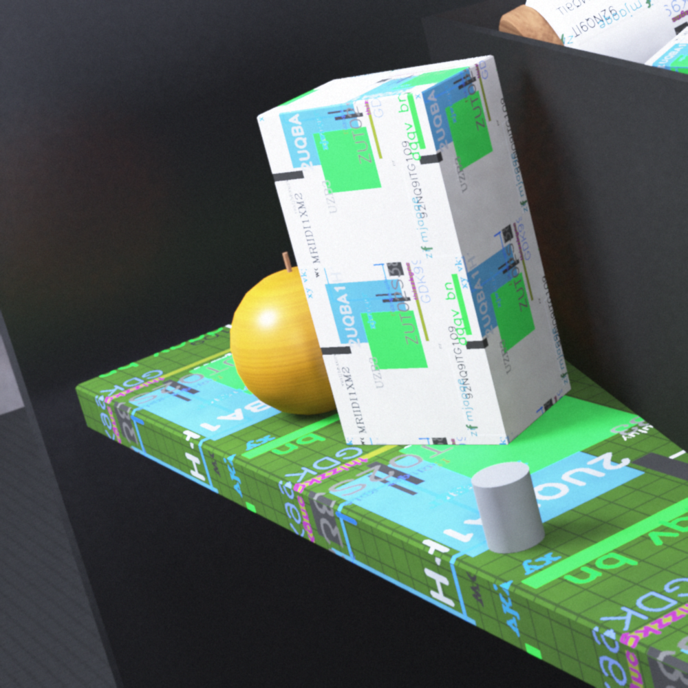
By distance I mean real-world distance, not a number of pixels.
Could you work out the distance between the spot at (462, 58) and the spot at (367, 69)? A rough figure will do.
33 cm
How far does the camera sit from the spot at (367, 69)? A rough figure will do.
124 cm
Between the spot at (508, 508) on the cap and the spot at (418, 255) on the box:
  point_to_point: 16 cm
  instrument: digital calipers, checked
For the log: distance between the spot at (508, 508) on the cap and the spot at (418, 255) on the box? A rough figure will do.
16 cm
